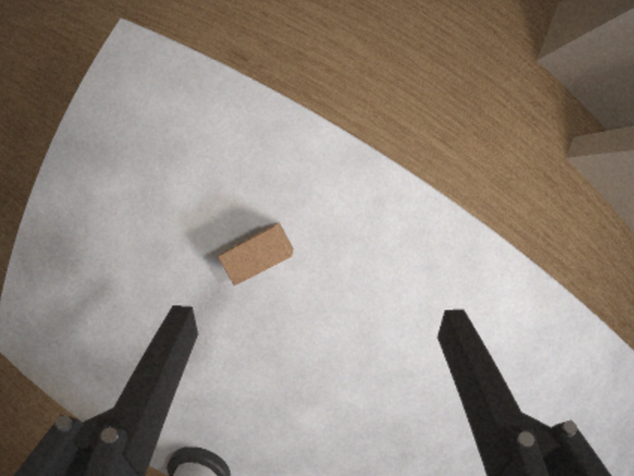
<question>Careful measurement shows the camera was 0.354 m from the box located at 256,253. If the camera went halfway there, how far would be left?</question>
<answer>That would be 0.177 m.</answer>
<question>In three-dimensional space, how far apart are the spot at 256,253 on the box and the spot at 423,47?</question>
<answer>Straight line: 1.248 m.</answer>
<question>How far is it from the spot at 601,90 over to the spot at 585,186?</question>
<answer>Straight line: 0.446 m.</answer>
